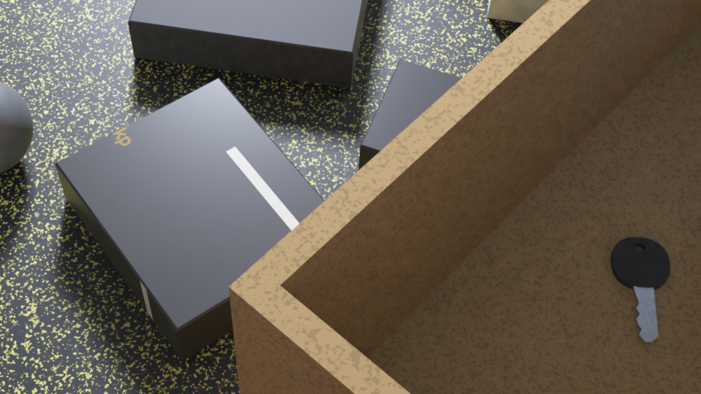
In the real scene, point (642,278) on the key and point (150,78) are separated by 9 inches, point to point.
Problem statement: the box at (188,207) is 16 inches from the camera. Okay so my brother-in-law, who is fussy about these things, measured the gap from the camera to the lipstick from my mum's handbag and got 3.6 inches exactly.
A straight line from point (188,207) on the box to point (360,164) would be 2.6 inches long.
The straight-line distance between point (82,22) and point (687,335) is 11.1 inches.
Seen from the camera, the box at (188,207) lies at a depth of 16 inches.
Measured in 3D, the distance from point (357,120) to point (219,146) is 2.7 inches.
